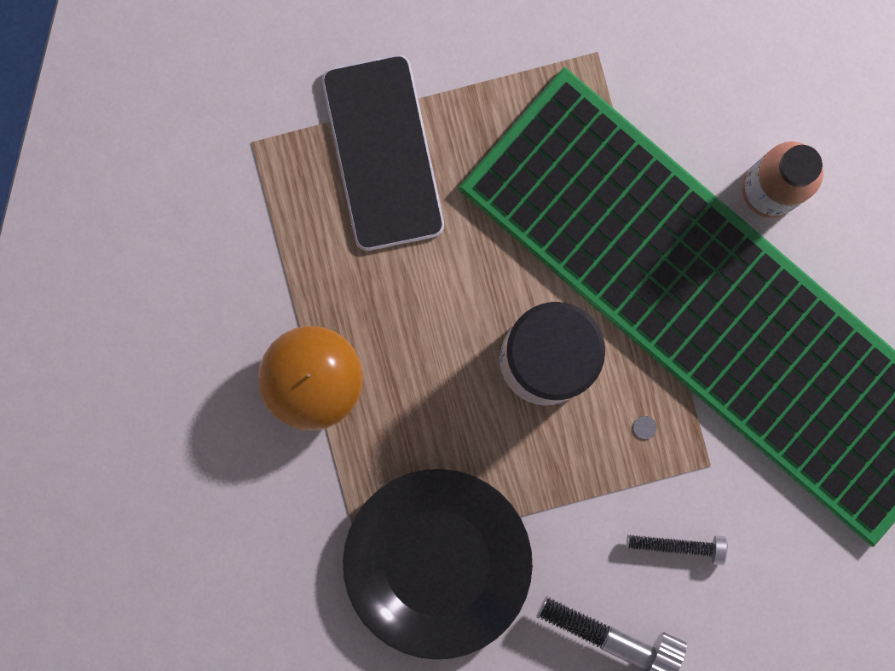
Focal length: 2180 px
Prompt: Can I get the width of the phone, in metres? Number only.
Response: 0.07

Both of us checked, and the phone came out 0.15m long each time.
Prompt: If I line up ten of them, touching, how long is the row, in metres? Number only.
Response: 1.5

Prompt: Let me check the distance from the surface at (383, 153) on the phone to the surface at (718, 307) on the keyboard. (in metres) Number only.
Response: 0.29

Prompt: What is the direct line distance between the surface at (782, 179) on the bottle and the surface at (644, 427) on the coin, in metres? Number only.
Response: 0.23

